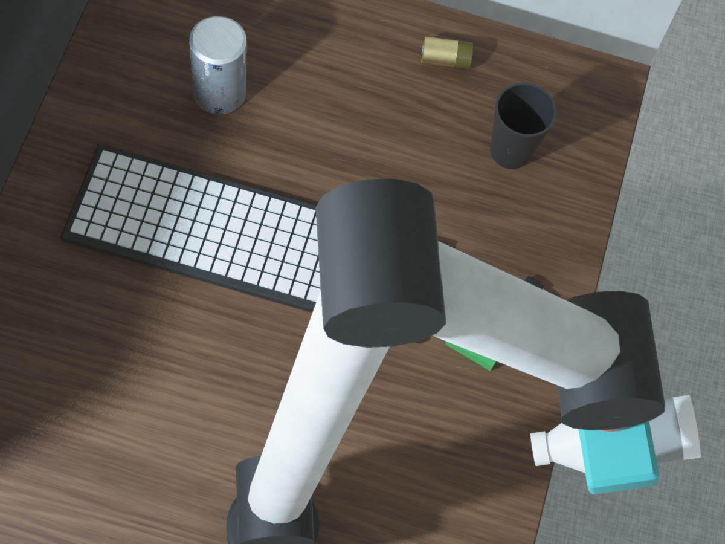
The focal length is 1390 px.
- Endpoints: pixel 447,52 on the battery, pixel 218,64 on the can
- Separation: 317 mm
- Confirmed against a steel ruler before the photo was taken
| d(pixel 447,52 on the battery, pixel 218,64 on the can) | 317 mm |
